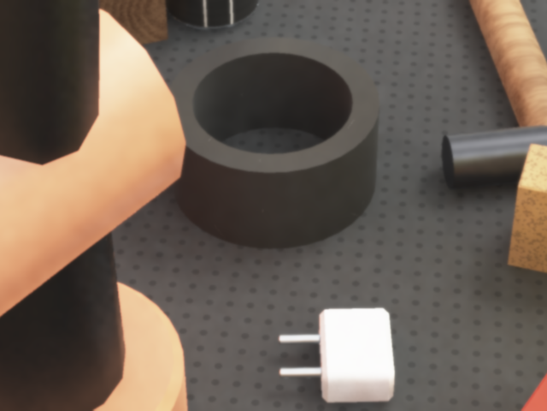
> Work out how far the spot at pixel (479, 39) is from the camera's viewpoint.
Around 81.8 cm.
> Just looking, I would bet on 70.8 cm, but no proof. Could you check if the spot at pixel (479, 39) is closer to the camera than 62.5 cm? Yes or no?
no
